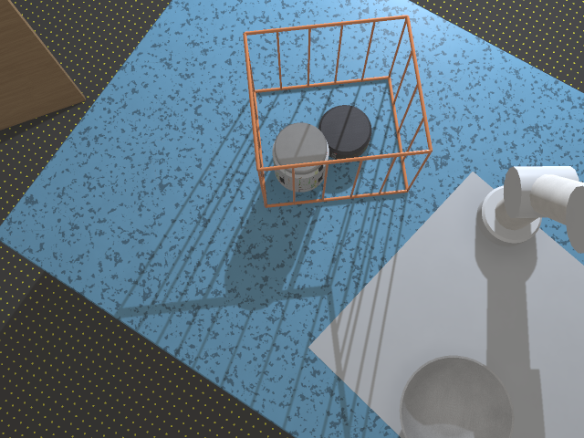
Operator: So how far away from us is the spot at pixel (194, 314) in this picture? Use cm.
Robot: 94
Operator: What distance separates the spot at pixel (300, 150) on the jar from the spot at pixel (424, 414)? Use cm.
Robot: 42.6
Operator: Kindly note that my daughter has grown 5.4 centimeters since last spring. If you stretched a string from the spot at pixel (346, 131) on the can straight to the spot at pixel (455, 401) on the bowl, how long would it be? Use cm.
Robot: 43.9
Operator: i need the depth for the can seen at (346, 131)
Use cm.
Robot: 97.2
